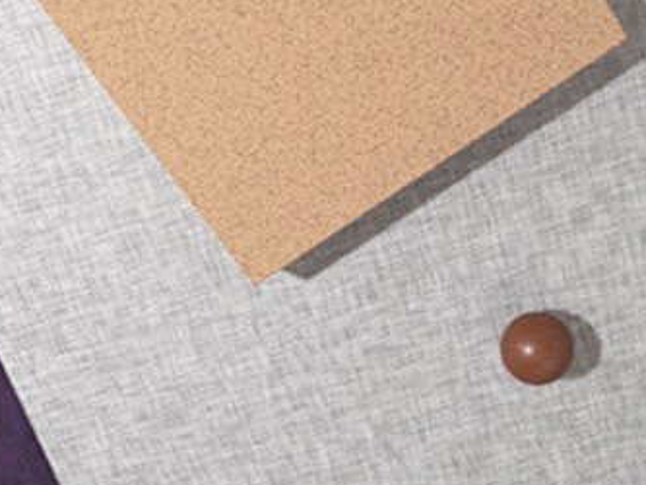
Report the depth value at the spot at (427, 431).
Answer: The depth is 50.6 centimeters.
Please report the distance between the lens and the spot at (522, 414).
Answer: Estimated at 49.5 centimeters.
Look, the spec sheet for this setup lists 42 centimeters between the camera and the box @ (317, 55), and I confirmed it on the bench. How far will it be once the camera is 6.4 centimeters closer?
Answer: That comes to 35.6 centimeters.
